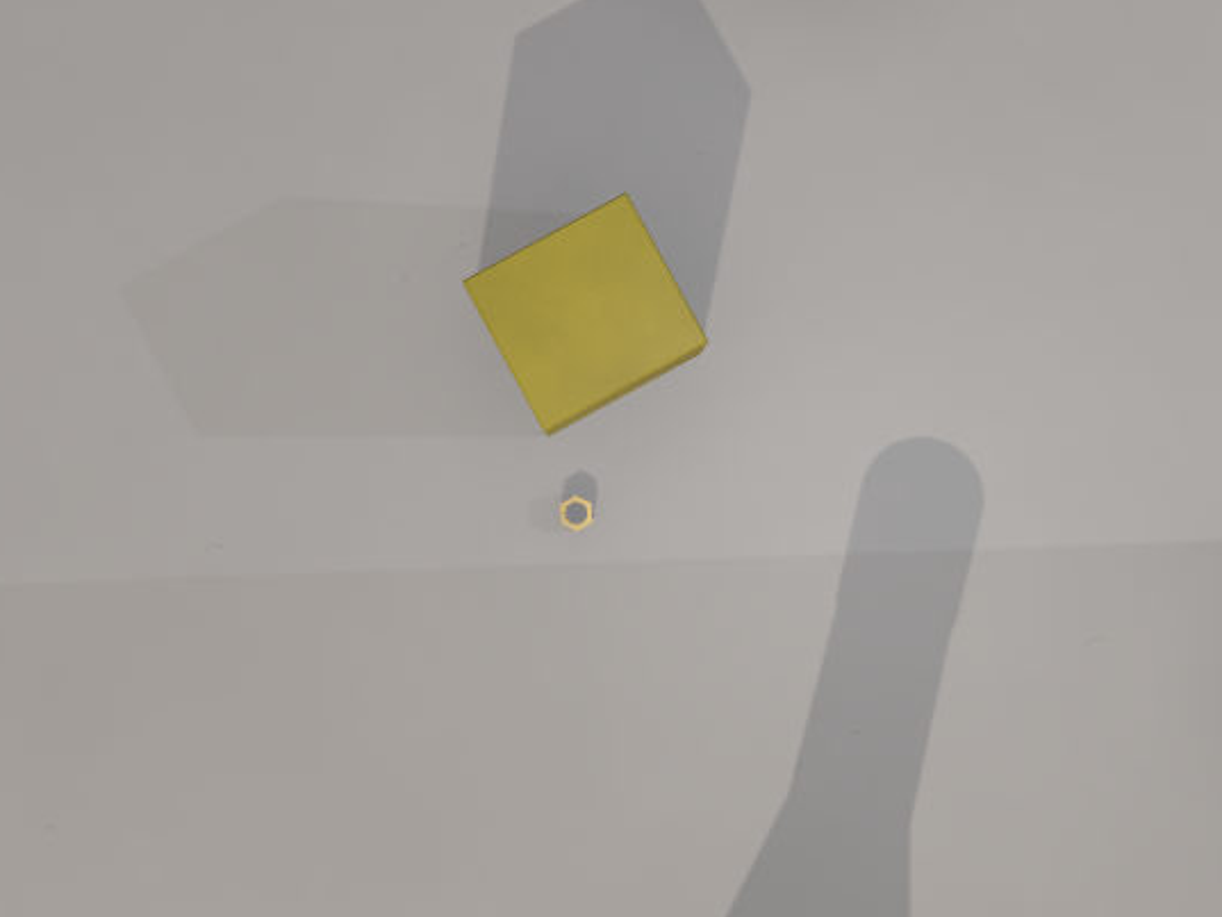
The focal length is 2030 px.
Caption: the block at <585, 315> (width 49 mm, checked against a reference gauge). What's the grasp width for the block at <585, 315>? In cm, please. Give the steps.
Real size = 4.9 cm (your figure)
Answer: 4.9 cm
